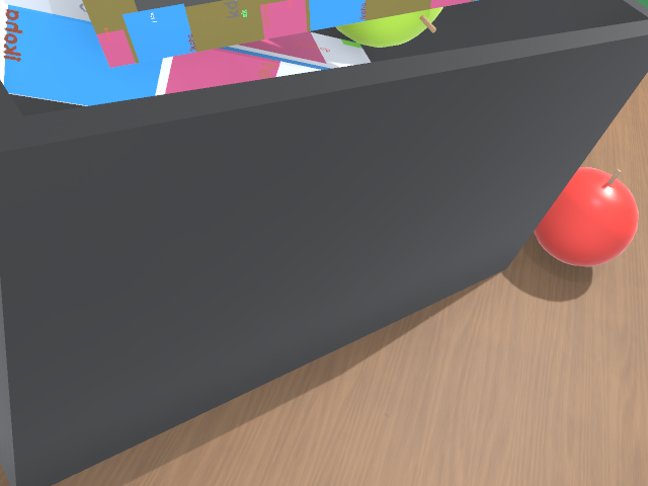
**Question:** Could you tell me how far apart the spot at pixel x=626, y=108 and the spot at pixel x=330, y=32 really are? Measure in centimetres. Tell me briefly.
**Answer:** approx 33.4 centimetres

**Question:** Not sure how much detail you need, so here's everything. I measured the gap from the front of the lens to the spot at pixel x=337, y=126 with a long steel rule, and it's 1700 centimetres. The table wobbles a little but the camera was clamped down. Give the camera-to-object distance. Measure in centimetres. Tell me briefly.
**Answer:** About 20.1 centimetres, going by the photo. Is 1700 centimetres a typo?

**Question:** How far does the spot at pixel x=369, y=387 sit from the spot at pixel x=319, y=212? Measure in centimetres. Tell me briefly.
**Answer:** Somewhere around 13.2 centimetres.

